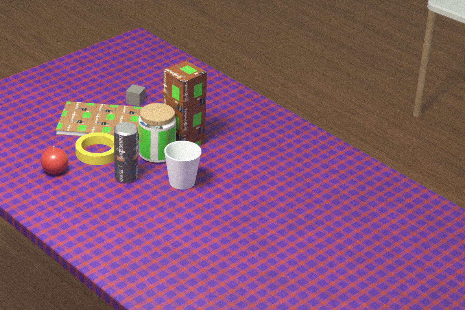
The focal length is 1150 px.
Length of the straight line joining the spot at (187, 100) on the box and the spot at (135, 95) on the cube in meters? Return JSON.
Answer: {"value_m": 0.27}
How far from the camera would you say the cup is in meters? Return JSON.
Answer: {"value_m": 2.53}
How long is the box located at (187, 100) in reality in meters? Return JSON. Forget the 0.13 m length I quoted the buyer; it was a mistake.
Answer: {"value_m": 0.18}
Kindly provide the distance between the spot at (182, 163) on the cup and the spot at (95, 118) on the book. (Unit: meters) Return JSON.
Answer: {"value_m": 0.36}
